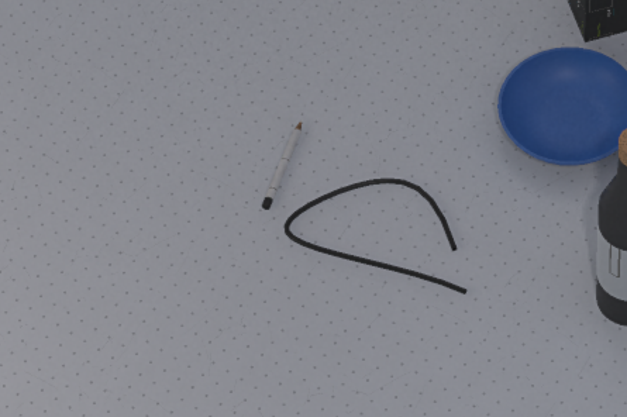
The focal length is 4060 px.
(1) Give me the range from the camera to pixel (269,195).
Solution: 3.5 m
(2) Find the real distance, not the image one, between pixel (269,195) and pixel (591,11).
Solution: 0.33 m
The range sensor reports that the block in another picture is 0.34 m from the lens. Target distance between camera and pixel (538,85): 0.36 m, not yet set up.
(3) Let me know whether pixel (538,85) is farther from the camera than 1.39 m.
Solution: yes
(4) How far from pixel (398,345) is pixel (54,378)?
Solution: 0.29 m
